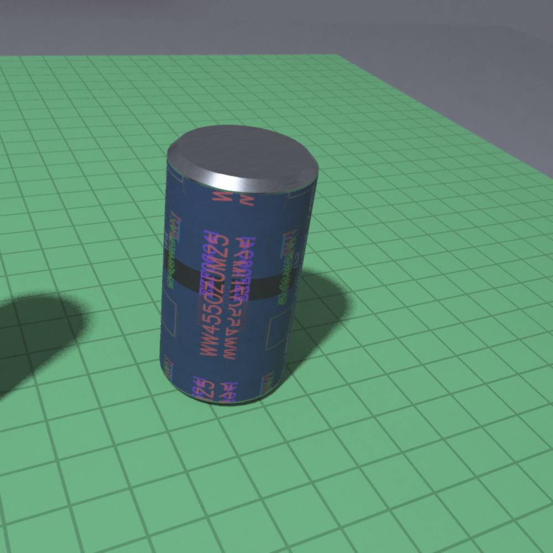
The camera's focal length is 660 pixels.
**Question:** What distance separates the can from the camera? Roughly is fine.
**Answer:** around 0.28 meters

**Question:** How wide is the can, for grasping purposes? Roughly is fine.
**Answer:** around 0.06 meters

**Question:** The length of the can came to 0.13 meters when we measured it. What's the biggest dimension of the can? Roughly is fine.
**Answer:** 0.13 meters

